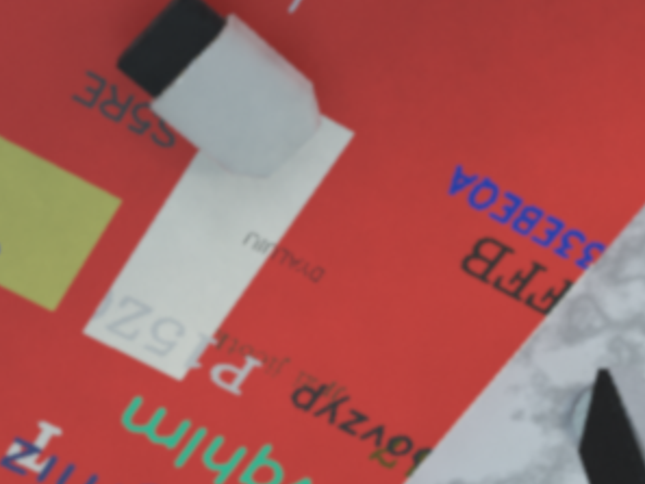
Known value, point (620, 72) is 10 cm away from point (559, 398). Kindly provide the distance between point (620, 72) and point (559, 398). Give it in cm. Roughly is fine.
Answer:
10 cm.
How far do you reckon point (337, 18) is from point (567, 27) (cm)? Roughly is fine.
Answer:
5 cm.
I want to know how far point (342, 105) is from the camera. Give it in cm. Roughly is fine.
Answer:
26 cm.
